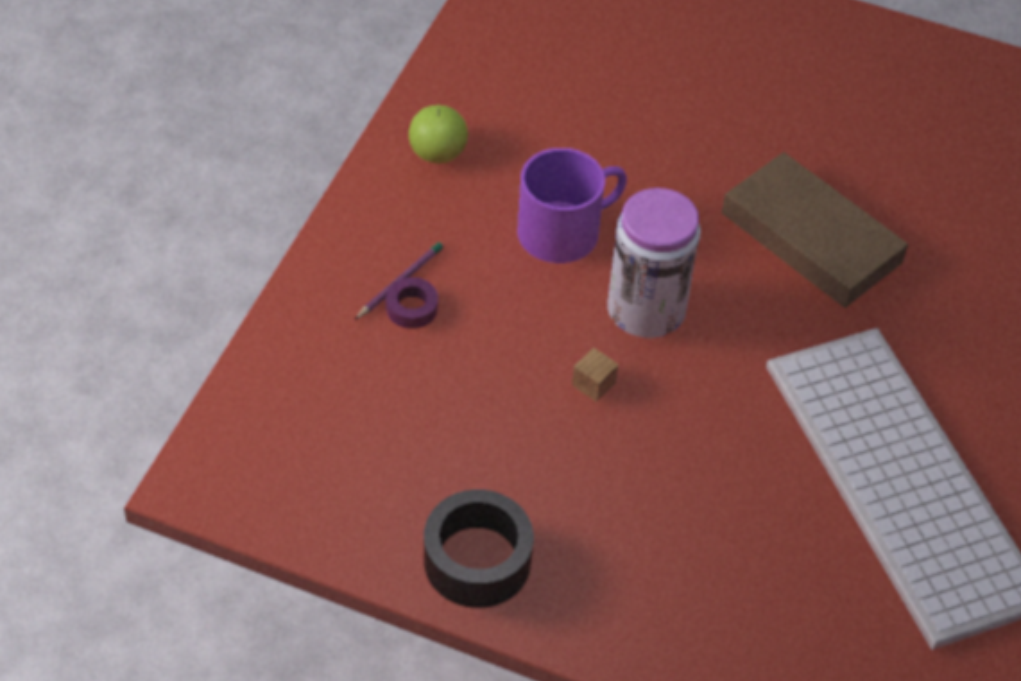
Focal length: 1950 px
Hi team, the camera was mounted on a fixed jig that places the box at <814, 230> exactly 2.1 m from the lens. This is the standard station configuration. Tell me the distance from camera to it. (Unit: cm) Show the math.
Distance: about 210.0 cm (given)
There's nothing to calculate: the depth is 210.0 cm.
